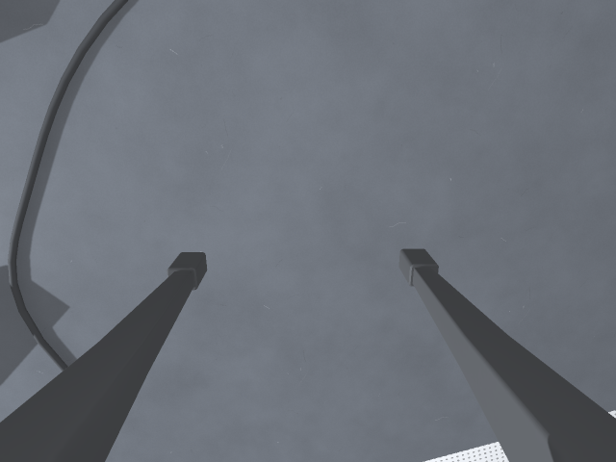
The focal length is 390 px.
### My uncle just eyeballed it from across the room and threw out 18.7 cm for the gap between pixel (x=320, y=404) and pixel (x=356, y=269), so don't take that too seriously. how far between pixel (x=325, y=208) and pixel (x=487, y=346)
17.9 cm

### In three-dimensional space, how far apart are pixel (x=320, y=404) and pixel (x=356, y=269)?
About 11.8 cm.

